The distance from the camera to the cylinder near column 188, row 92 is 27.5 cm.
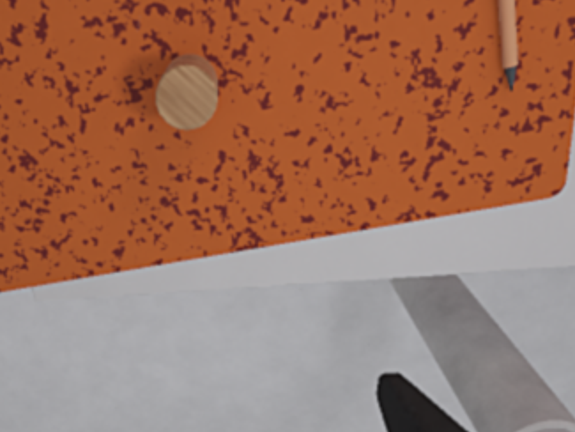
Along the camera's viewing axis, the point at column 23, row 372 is 91.9 cm out.
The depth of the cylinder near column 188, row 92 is 27.5 cm.
